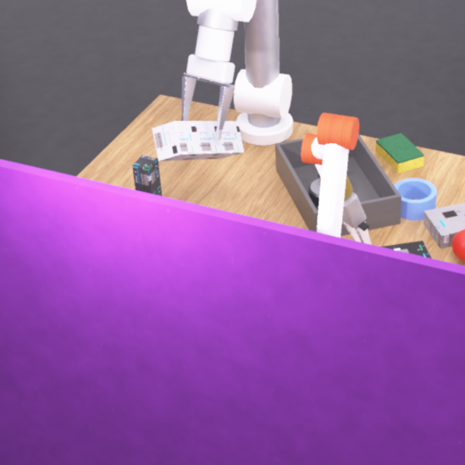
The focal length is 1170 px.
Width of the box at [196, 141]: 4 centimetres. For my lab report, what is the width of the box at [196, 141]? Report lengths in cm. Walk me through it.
Physical size = 4.0 cm (your figure)
So the width is 4.0 cm.
